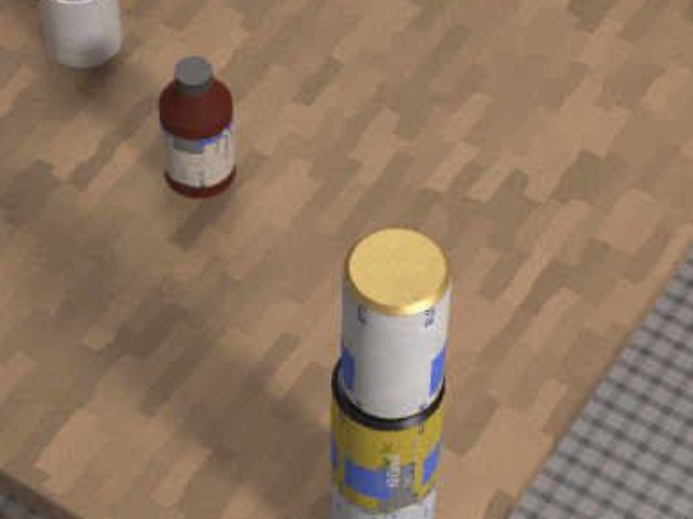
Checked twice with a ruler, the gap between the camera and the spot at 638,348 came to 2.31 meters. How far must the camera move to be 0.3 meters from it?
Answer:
2.01 meters.
